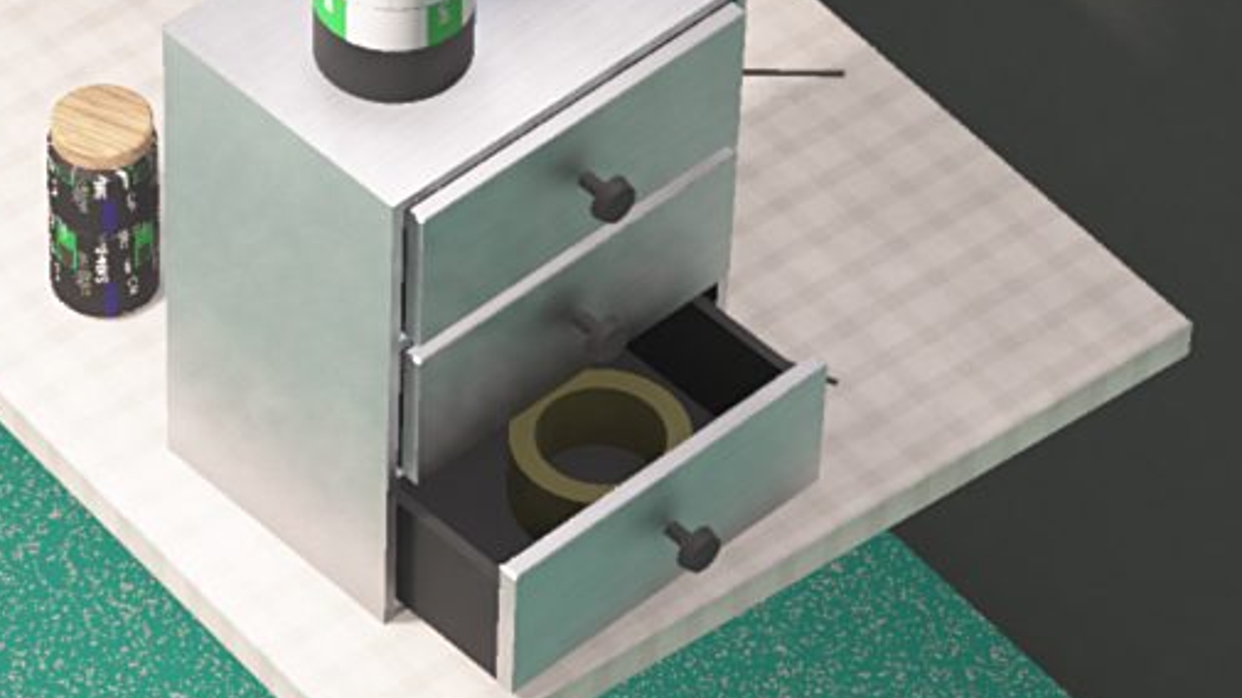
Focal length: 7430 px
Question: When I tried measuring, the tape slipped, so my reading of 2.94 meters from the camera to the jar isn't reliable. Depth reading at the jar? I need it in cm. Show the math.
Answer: Real size ≈ 6.3 cm
Edges: (47, 201), (158, 201)
Size in the image = 158 - 47 = 111 px
Distance from the camera = focal length · real size / size in the image = 7430 · 6.3 / 111 = 421.7 cm
